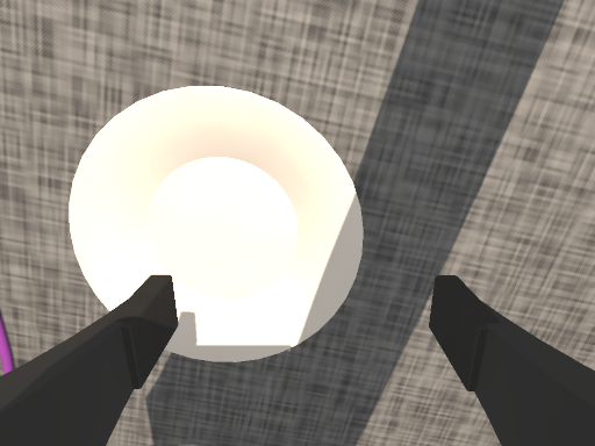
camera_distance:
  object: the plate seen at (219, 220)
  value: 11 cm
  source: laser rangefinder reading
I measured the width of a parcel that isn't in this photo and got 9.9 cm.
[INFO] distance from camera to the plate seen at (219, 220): 11 cm
